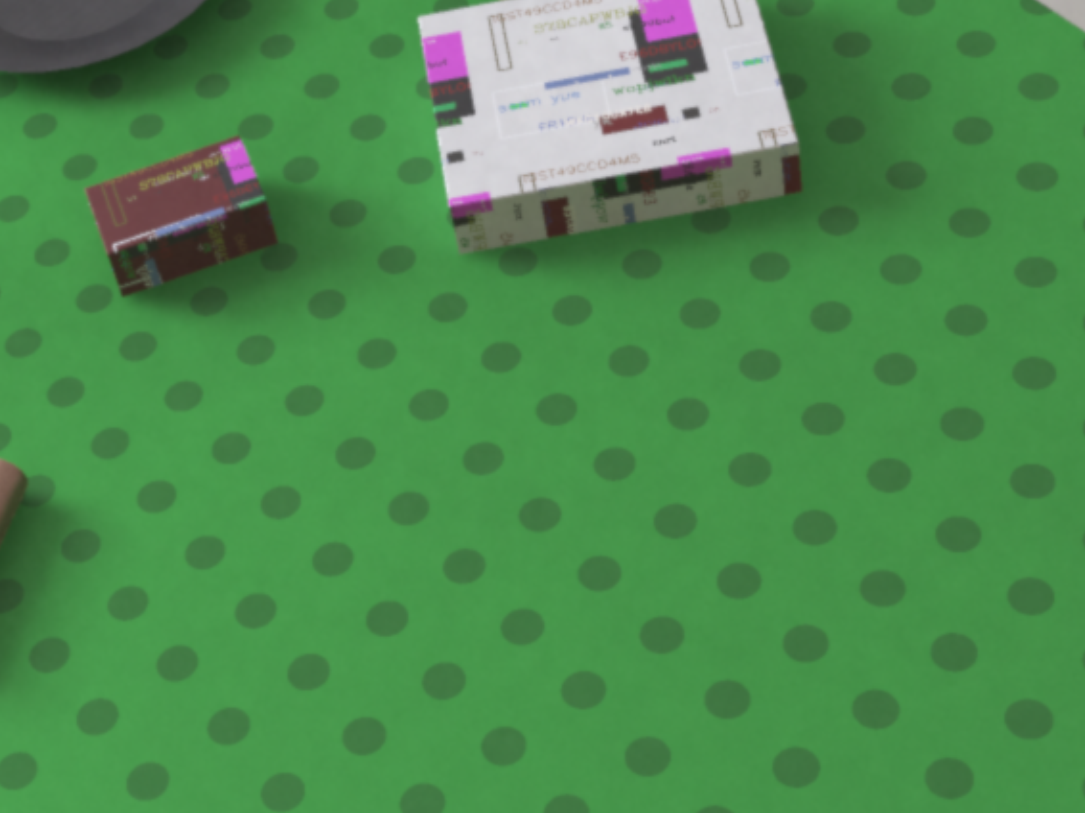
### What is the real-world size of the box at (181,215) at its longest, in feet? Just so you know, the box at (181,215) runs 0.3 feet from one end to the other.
0.3

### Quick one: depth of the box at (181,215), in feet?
5.1

